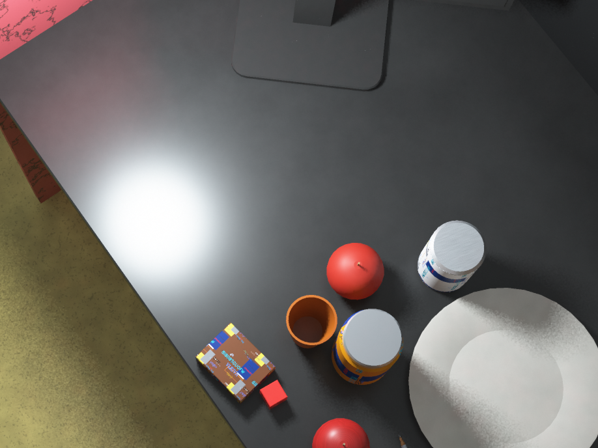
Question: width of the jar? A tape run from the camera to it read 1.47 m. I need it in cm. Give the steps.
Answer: Depth ≈ 147.0 cm (your figure)
Opposite edges: (339, 332), (395, 361)
Span in pixels = √((395 - 339)² + (361 - 332)²) = 63 px
Focal length ≈ 1170 px
Physical span = depth · span in pixels / focal length = 147.0 · 63 / 1170 = 7.9 cm
